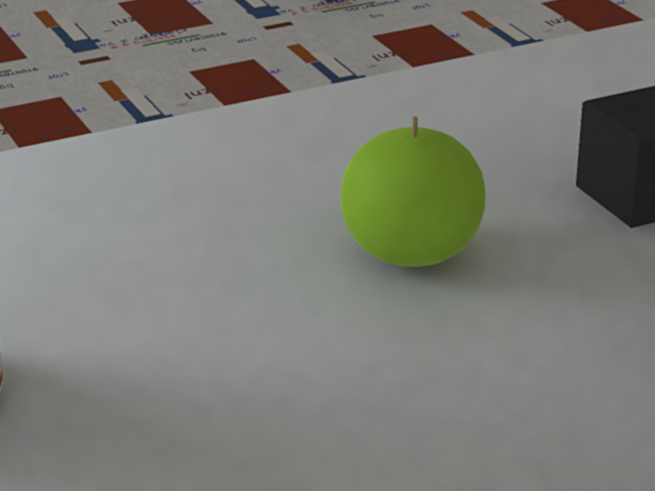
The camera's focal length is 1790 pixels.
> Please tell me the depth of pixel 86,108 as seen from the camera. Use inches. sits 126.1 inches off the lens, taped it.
126.1 inches
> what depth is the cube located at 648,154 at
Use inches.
About 45.4 inches
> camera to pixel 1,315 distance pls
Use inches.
About 42.6 inches
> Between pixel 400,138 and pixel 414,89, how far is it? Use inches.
About 10.7 inches
